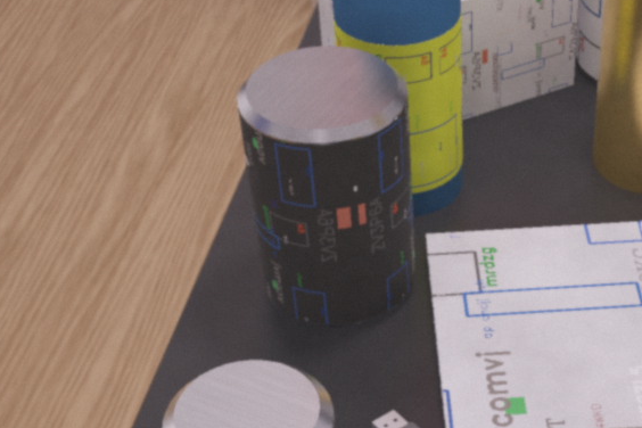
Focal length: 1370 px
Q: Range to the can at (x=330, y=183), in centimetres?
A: Approx. 58.6 cm
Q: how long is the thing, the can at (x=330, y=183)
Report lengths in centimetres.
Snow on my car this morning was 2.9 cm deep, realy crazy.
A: Approx. 12.6 cm
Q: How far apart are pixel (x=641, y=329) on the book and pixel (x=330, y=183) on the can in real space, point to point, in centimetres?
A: Approx. 15.8 cm
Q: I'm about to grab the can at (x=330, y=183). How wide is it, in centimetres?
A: Approx. 7.2 cm
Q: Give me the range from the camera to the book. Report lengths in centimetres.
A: Approx. 63.3 cm
